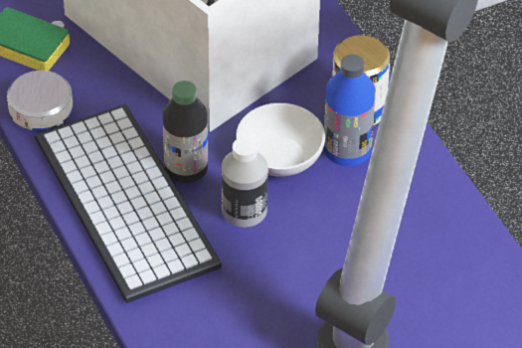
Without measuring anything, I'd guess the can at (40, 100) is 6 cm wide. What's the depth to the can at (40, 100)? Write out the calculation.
Physical size: about 8.4 cm
Endpoints: (8, 100), (72, 100)
Apparent size = 72 - 8 = 64 px
Focal length: about 2120 px
Depth = focal length * physical size / apparent size = 2120 * 8.4 / 64 = 278.2 cm
